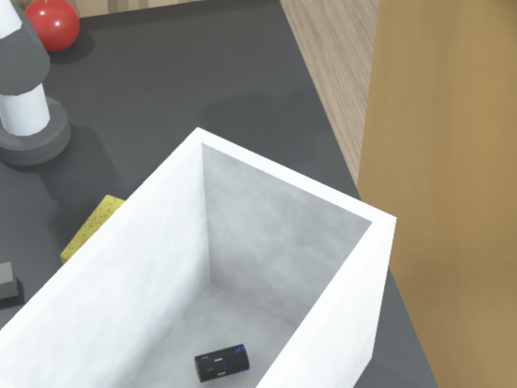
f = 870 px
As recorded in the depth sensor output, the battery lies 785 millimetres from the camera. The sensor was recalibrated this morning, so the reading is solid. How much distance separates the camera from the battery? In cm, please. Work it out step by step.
Depth ~ 78.5 cm (as stated)
There's nothing to calculate: the depth is 78.5 cm.
